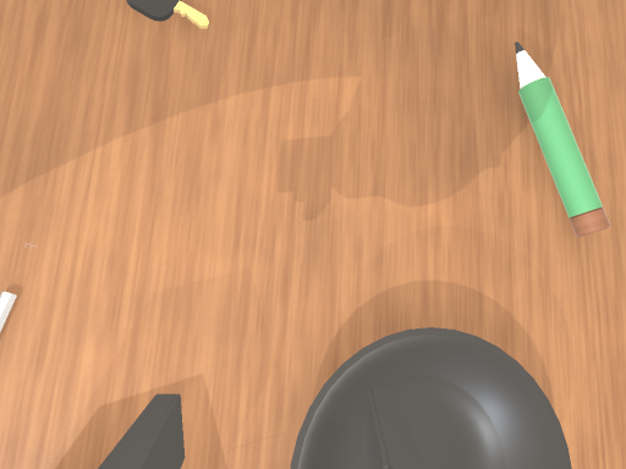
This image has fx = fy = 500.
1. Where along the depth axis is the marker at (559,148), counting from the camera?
About 276 mm from the camera.
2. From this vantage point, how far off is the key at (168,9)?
That's 253 mm.
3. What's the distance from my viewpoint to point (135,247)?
About 229 mm.
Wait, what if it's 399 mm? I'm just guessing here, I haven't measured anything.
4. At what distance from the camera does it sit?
Roughly 229 mm from the viewpoint.
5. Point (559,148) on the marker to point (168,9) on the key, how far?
I get 220 mm.
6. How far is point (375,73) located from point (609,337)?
~194 mm
